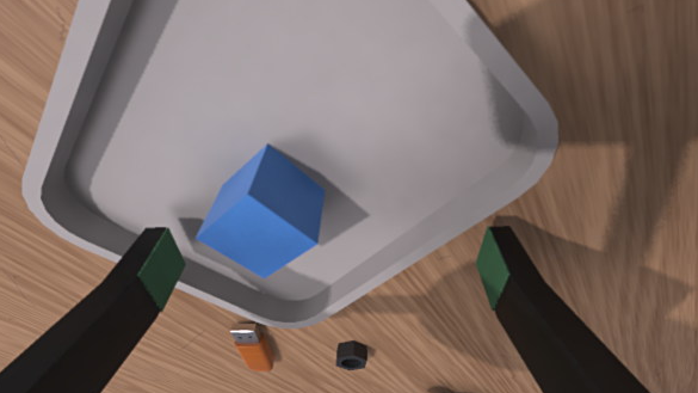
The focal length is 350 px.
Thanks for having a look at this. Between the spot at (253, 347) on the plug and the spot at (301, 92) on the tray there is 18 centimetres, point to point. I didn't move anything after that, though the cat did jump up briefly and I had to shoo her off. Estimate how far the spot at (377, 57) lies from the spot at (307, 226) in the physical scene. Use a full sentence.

The straight-line distance between the spot at (307, 226) and the spot at (377, 57) is 6.3 centimetres.

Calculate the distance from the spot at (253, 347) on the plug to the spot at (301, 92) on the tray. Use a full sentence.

Going straight from the spot at (253, 347) on the plug to the spot at (301, 92) on the tray covers 18 centimetres.

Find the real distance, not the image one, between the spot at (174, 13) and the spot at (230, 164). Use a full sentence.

Measured point to point, the spot at (174, 13) and the spot at (230, 164) are 5.6 centimetres apart.

